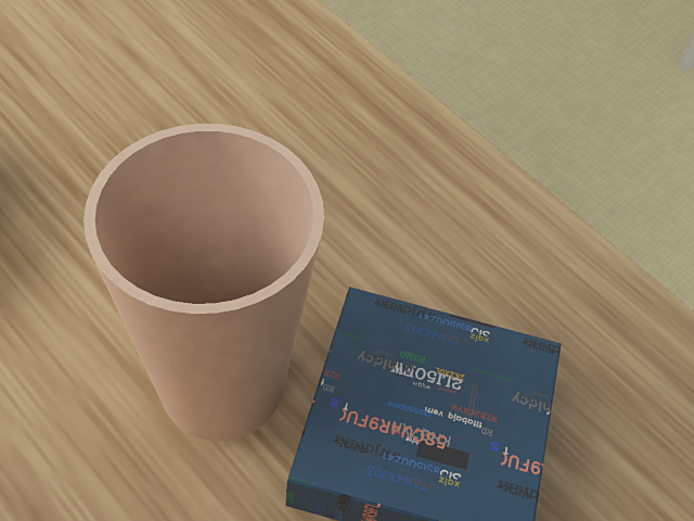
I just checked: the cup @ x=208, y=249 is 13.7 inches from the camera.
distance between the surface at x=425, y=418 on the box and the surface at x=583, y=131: 57.7 inches
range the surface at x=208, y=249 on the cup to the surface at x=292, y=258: 1.6 inches
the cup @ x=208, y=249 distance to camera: 13.7 inches
